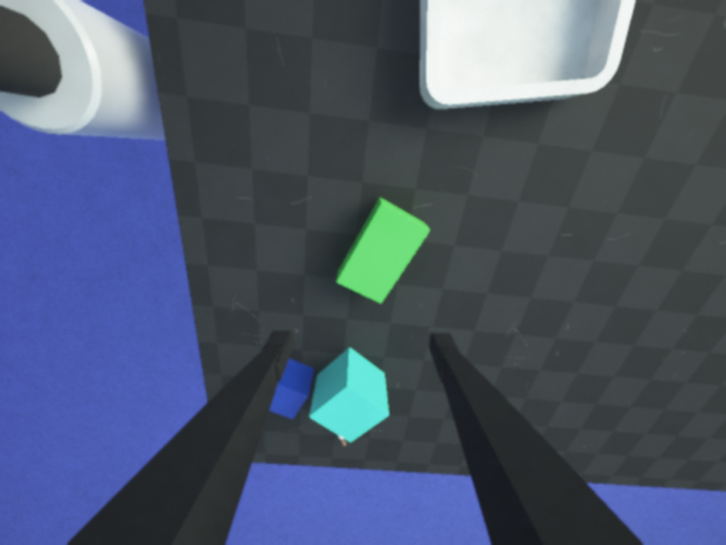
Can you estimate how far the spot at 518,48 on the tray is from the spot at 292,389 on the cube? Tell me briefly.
It's about 33.5cm.

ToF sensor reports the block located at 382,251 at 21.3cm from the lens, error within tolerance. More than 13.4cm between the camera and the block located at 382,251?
yes

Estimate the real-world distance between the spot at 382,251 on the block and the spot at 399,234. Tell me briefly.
1.9cm

